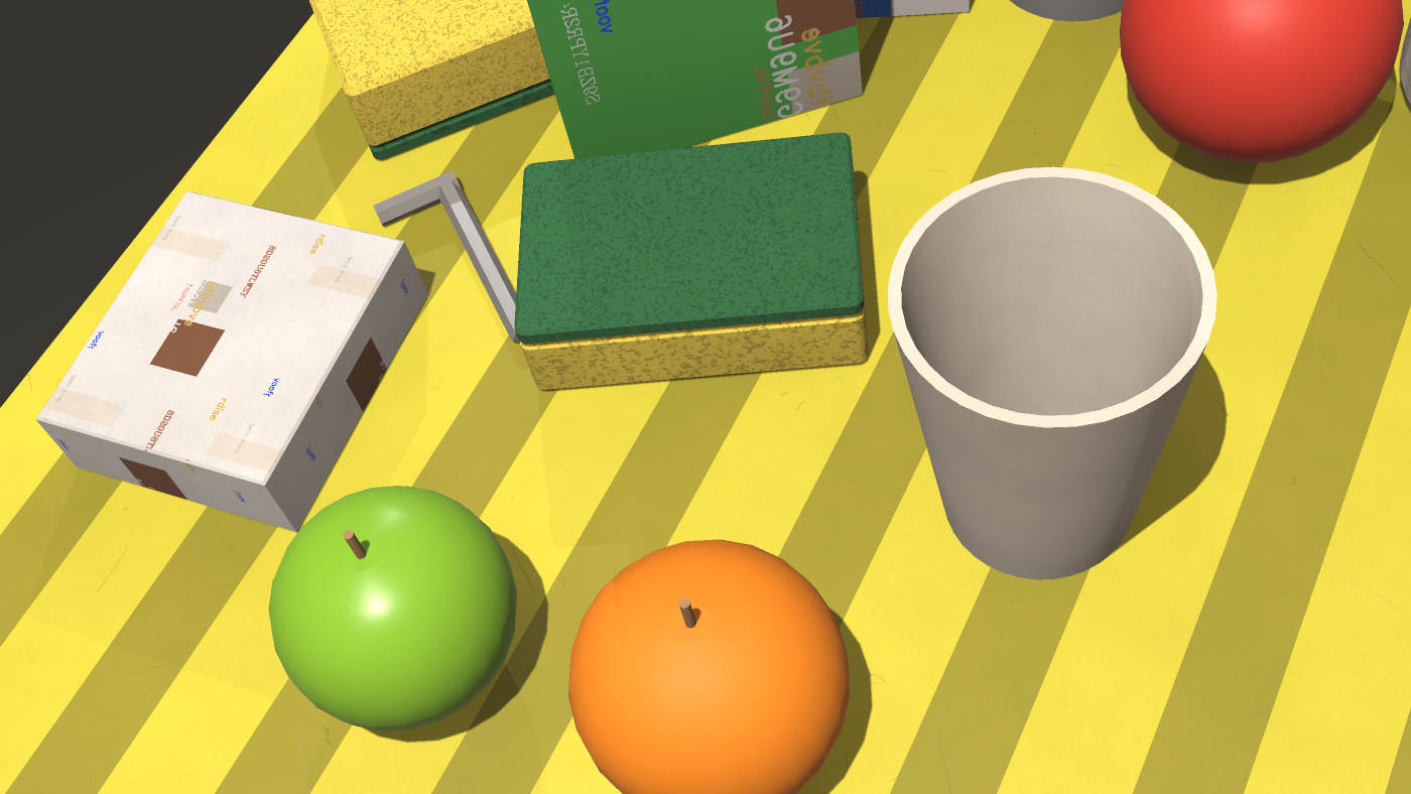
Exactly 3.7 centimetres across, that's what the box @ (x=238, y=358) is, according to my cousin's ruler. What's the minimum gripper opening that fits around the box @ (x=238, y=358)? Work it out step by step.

Real size ~ 3.7 cm (your figure)
No estimate is needed, so the answer is 3.7 cm.
